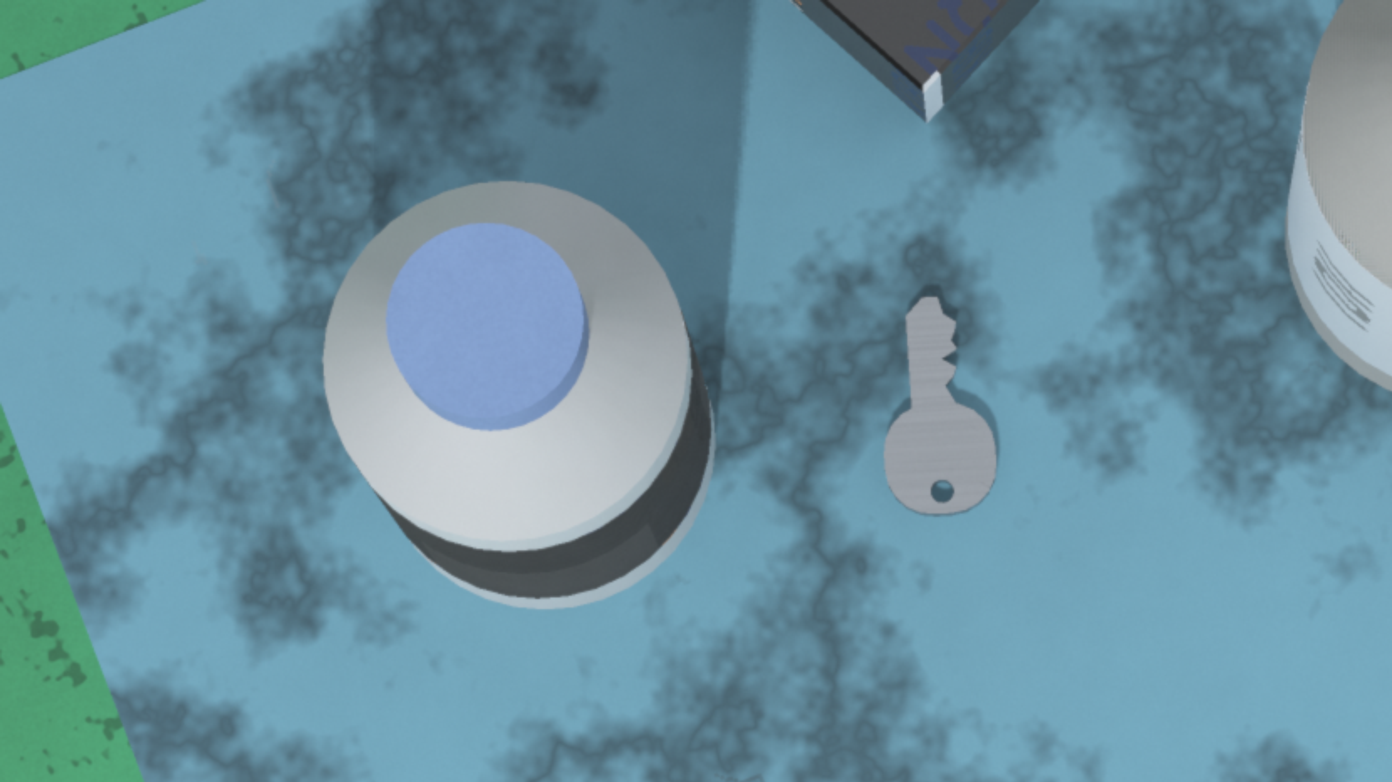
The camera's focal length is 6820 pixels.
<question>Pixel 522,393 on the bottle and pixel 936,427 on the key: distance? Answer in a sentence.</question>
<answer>Pixel 522,393 on the bottle and pixel 936,427 on the key are 0.135 m apart.</answer>
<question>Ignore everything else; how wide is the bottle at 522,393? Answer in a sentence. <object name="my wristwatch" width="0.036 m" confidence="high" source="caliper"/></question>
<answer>Measured across, the bottle at 522,393 comes to 0.056 m.</answer>
